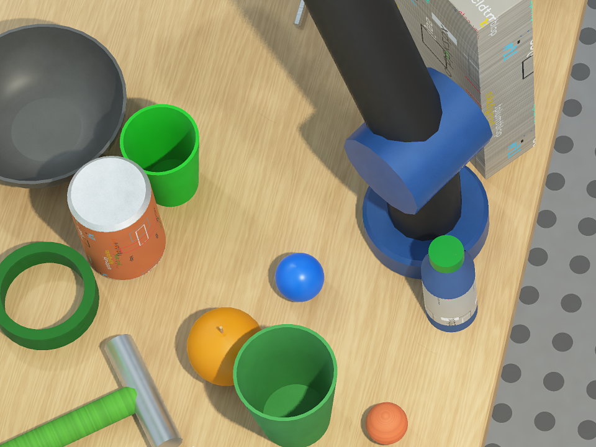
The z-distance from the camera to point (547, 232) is 3.6 m.
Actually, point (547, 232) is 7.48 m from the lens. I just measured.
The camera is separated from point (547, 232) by 7.48 m.
